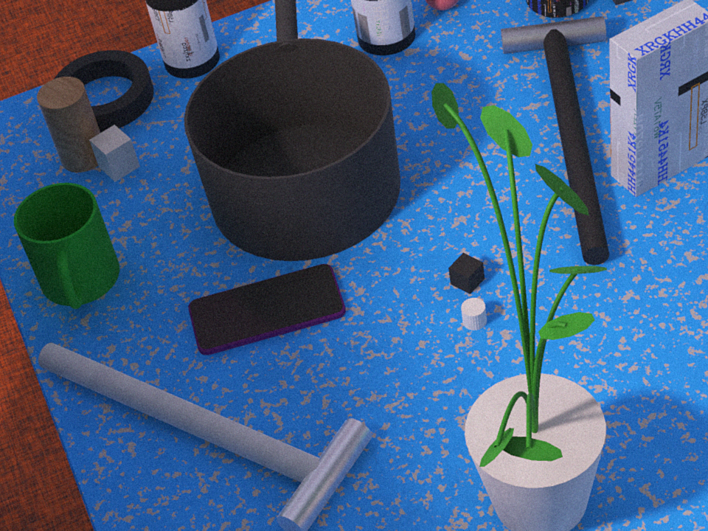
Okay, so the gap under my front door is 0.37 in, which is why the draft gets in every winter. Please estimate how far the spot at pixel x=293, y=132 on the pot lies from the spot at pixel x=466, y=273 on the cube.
Approx. 11.5 in
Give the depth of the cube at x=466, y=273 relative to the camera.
Approx. 55.3 in
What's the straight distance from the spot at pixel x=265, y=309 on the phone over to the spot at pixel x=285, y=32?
Approx. 11.6 in
